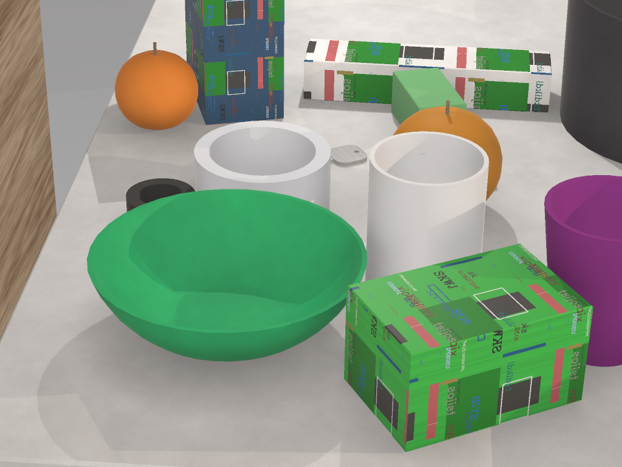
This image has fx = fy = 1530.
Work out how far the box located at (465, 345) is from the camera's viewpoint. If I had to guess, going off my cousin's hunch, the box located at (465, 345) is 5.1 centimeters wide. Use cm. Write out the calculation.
True size ≈ 10.2 cm
Opposite edges: (448, 260), (489, 427)
Size in pixels = √((489 − 448)² + (427 − 260)²) = 172 px
Depth = focal length × true size ÷ size in pixels = 1530 × 10.2 ÷ 172 = 90.7 cm
